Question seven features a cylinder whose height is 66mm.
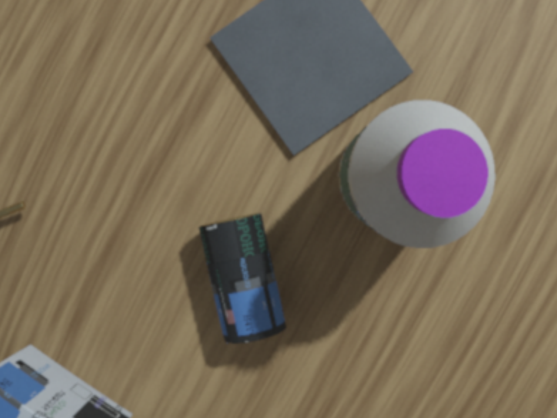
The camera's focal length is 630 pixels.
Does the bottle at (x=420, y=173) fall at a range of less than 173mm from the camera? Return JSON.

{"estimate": false}

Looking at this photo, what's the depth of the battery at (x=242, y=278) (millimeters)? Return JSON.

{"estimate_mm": 303}

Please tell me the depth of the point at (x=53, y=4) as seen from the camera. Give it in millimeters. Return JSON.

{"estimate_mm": 334}

